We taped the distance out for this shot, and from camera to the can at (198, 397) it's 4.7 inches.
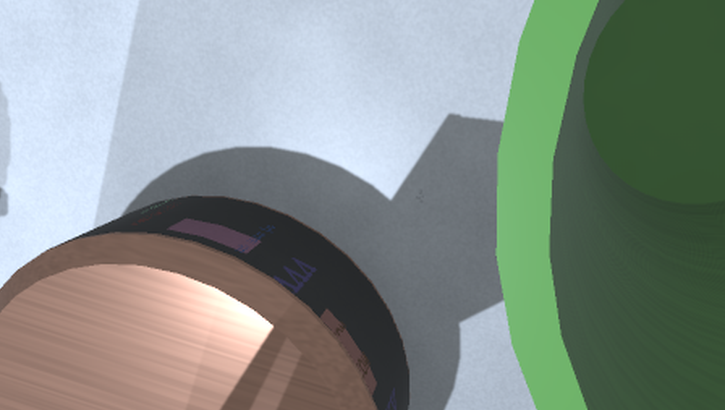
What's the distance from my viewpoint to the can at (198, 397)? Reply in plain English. It's 4.7 inches.
